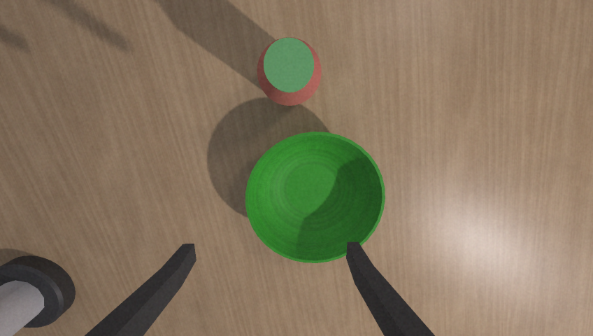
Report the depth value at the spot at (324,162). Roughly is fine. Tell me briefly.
Approximately 28 cm.
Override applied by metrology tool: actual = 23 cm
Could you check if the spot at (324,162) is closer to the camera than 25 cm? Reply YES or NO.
YES
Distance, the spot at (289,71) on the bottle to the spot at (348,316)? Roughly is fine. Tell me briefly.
27 cm
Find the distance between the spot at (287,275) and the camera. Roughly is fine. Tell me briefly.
The camera is 26 cm from the spot at (287,275).
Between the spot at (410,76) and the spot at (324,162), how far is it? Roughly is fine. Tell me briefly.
10 cm
